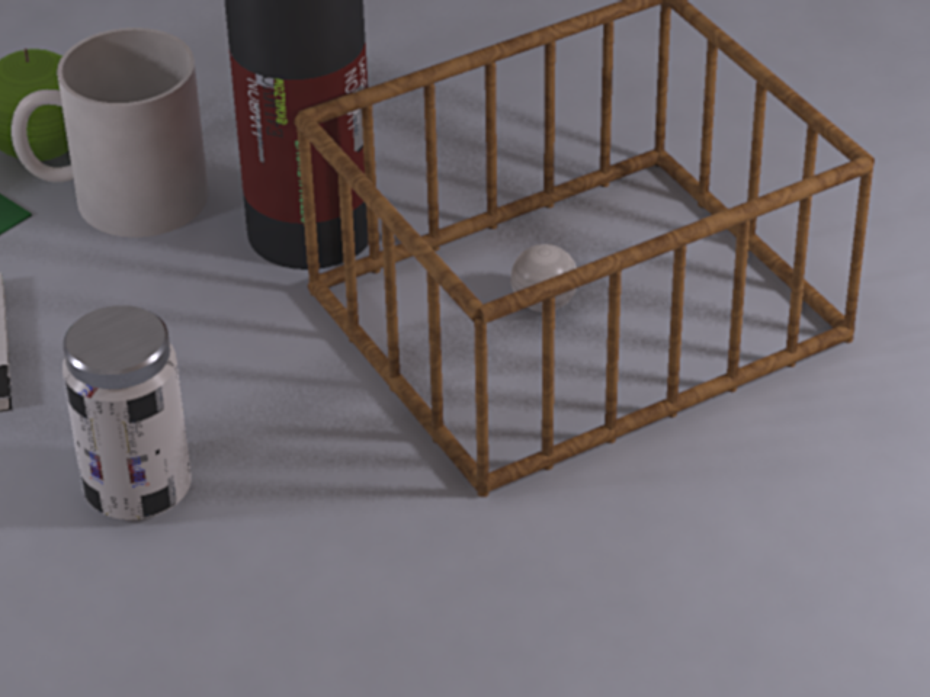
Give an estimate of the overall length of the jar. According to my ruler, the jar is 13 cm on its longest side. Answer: 13 cm.
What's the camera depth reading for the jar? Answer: 139 cm.
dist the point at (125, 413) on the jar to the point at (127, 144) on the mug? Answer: 28 cm.
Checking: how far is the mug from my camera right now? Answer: 160 cm.
